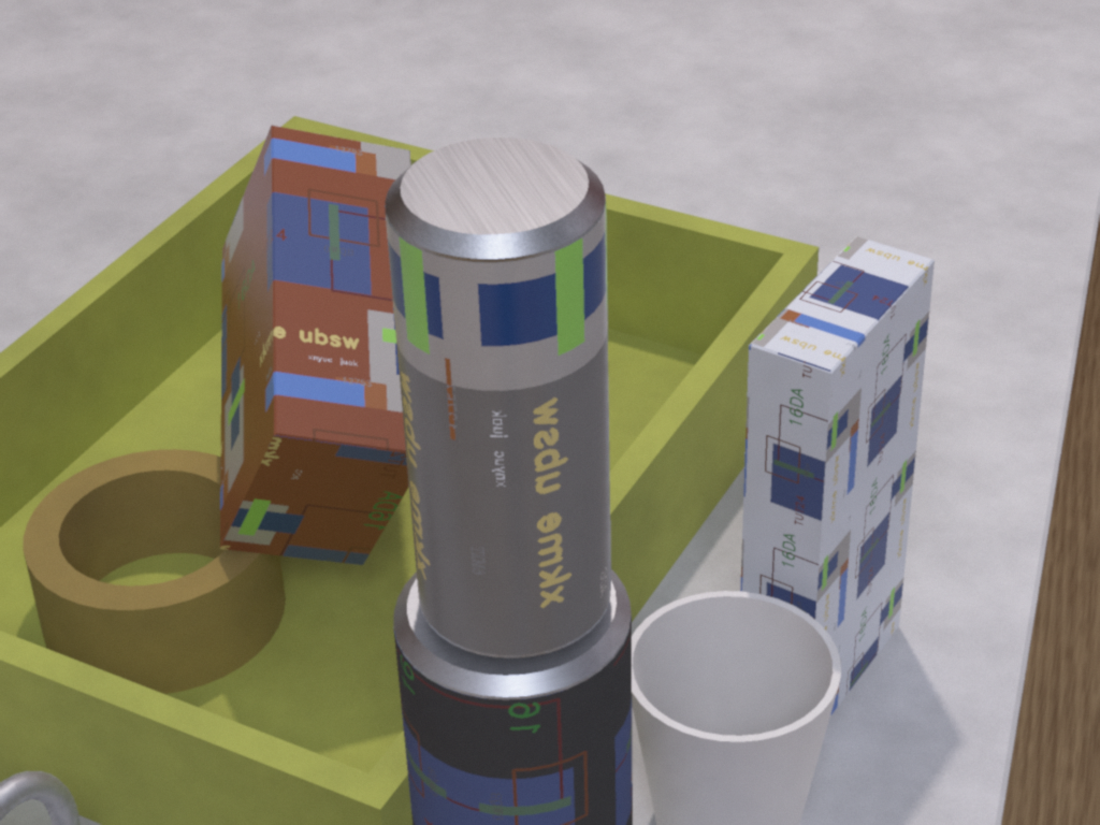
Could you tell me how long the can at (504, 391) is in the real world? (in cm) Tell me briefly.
13.9 centimetres, roughly.
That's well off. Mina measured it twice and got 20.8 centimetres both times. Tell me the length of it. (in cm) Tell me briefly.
From what you told me, 20.8 centimetres.
